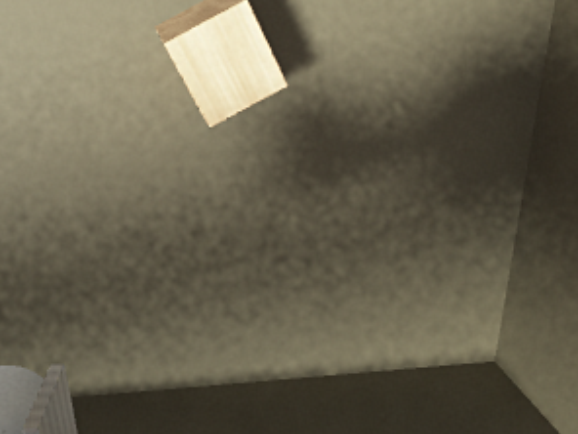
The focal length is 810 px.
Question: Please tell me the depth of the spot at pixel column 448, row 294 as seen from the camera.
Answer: About 13.5 inches.

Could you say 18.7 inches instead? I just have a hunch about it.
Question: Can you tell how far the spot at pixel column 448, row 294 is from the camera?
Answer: About 13.5 inches.

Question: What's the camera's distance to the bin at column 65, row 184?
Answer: About 11.4 inches.

